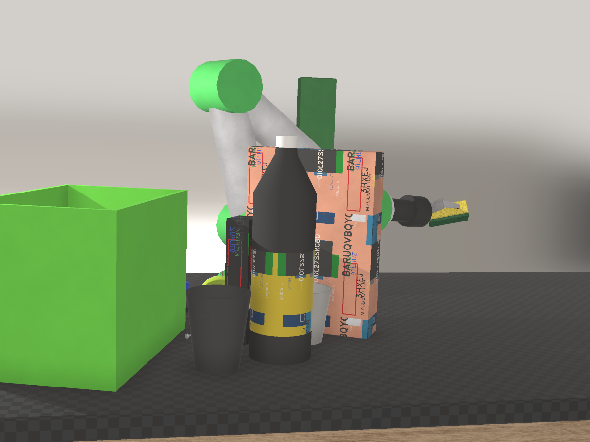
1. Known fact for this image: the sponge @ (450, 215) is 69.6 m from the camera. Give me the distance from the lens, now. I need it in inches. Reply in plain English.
That 69.6 m doesn't fit this picture. I'd estimate 69.6 inches.
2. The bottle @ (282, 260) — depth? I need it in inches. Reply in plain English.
40.4 inches or so.
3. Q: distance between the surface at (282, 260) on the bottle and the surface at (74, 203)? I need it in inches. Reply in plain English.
Close to 15.3 inches.
